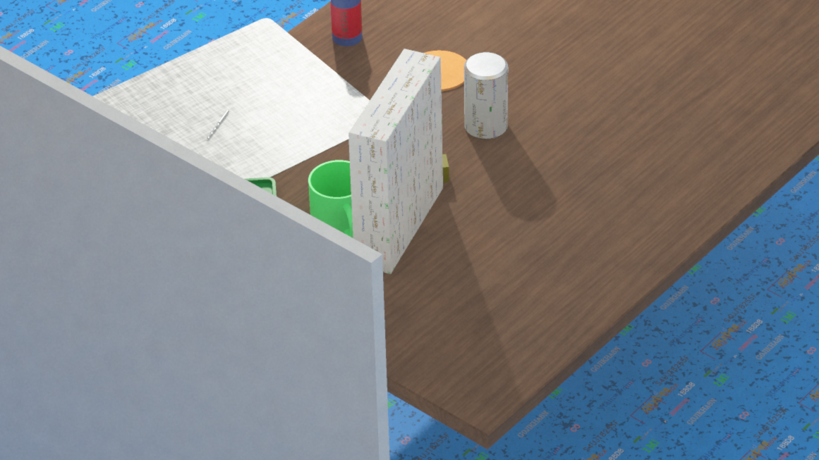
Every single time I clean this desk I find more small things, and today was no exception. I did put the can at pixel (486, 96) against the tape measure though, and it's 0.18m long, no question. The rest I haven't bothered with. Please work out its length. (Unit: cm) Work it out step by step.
Actual size = 18.0 cm (as stated)
So the length is 18.0 cm.
